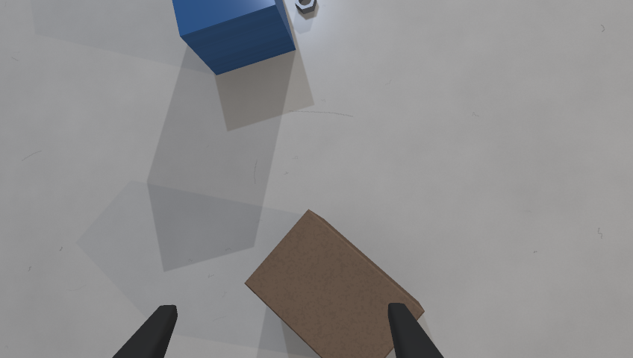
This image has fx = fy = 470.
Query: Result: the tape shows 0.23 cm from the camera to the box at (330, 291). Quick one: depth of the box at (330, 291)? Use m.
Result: 0.23 cm can't be right. It looks like about 0.232 metres.
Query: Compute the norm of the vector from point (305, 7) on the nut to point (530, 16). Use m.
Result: My estimate is 0.145 metres.
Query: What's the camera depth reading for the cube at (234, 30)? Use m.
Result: About 0.279 metres.
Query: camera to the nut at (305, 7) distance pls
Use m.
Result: 0.318 metres from the camera.
